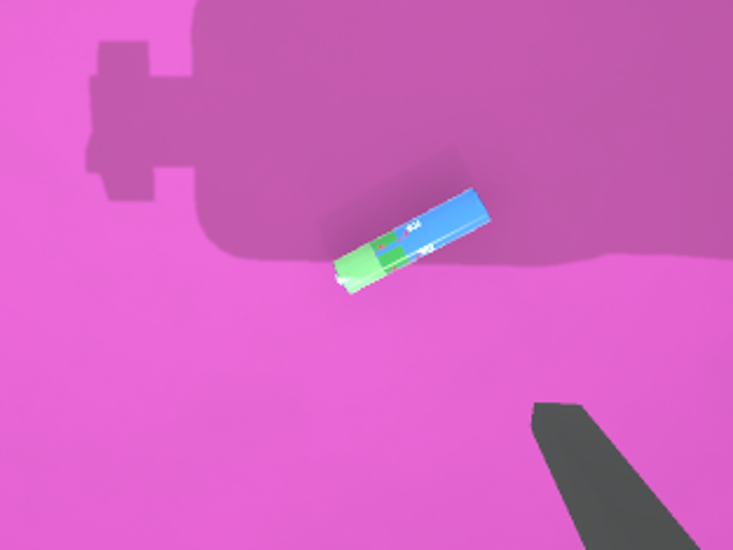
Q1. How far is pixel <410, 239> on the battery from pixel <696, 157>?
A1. 81 millimetres.

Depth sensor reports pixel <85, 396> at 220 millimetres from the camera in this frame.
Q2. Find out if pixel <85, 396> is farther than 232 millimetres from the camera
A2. No.

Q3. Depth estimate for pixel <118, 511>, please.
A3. 236 millimetres.

